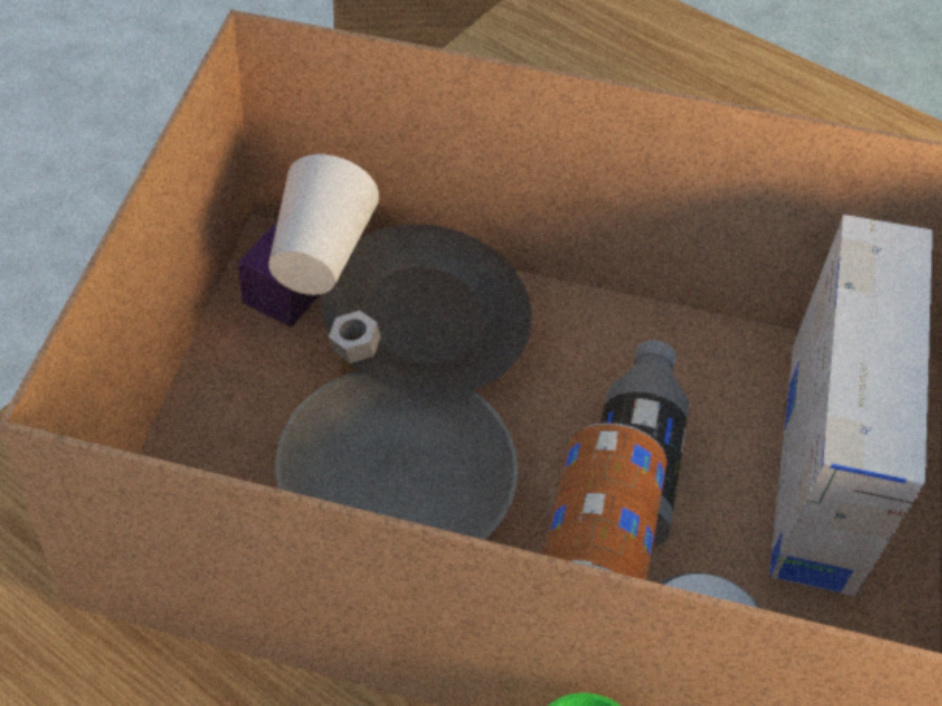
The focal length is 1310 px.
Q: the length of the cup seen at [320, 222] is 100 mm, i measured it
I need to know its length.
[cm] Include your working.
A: True span = 10.0 cm, as given
Answer: 10.0 cm
